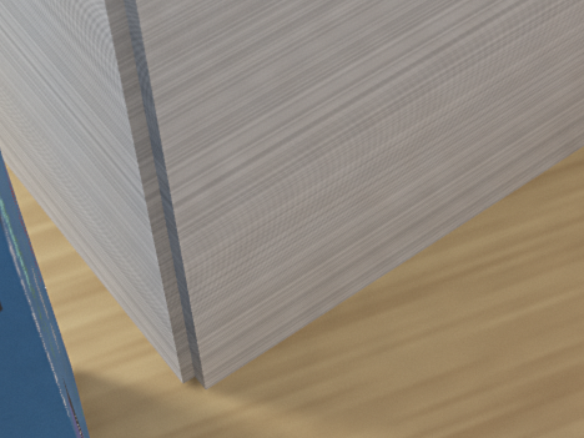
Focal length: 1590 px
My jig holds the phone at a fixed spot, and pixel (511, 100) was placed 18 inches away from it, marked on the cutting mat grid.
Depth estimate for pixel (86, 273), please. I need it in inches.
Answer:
19.3
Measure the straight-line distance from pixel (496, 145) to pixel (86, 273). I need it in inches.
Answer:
5.1
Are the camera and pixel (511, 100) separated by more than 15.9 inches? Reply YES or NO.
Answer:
YES
